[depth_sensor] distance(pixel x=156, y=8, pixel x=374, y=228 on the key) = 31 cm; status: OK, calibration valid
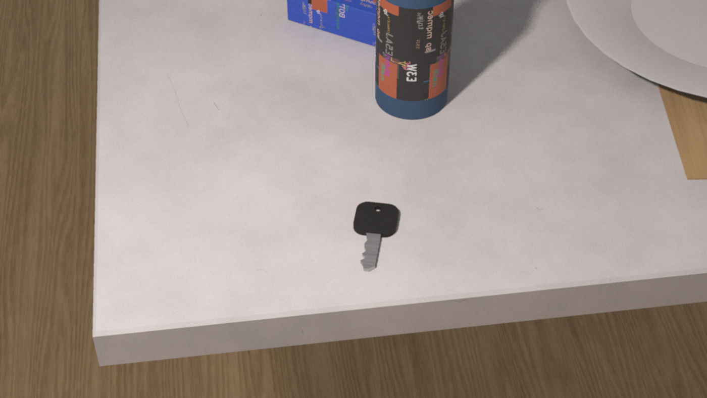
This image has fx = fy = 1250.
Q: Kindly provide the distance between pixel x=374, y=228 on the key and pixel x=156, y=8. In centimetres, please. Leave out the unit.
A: 31
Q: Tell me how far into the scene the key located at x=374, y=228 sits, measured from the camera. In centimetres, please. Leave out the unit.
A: 84
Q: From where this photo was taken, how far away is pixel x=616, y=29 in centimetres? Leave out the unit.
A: 97.9
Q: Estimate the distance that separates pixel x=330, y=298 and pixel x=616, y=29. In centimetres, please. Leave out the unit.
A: 34.7
